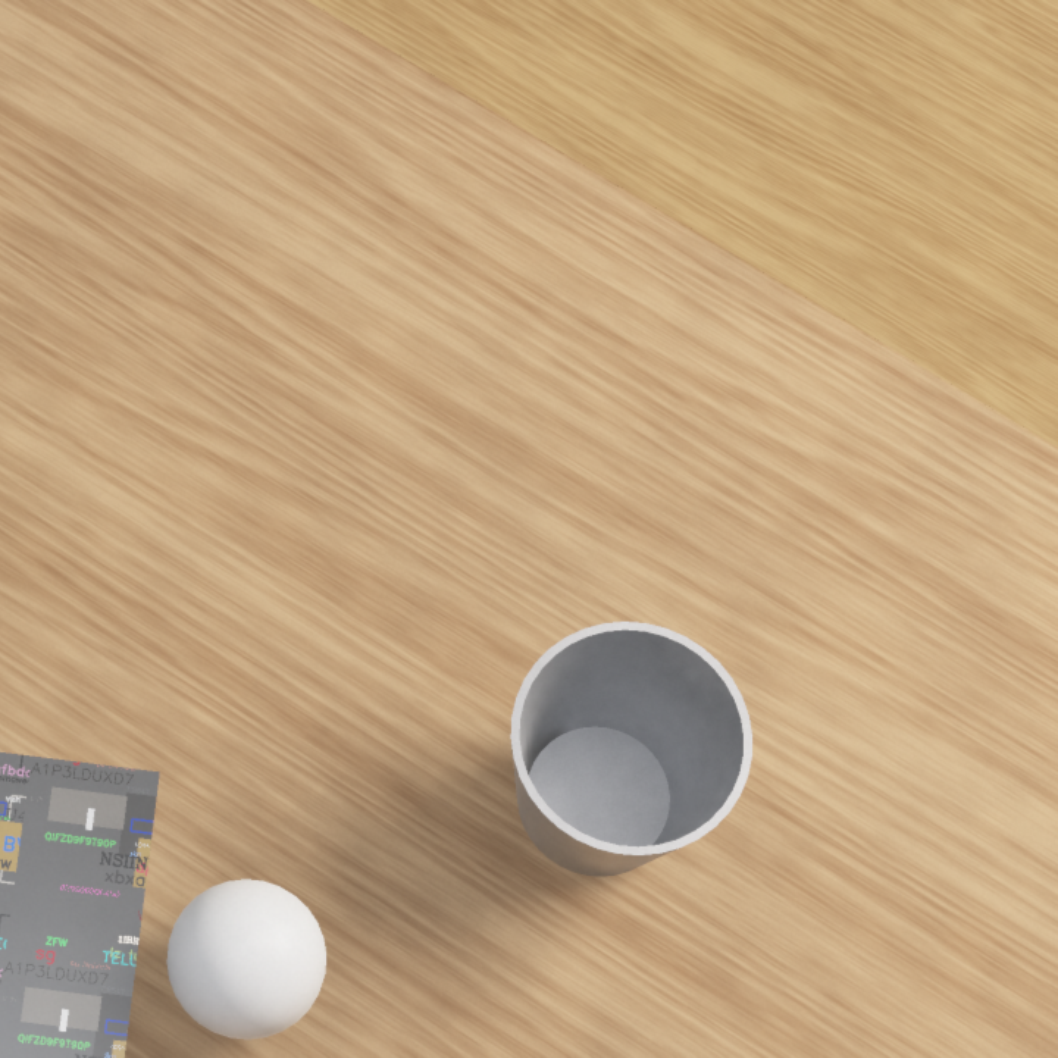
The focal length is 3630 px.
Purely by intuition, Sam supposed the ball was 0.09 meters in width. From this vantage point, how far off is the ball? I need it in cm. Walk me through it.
Real size ≈ 5.6 cm
Opposite edges: (190, 902), (302, 1015)
Size in the image = sqrt((302 - 190)^2 + (1015 - 902)^2) = 159 px
Distance from the camera = focal length * real size / size in the image = 3630 * 5.6 / 159 = 127.8 cm
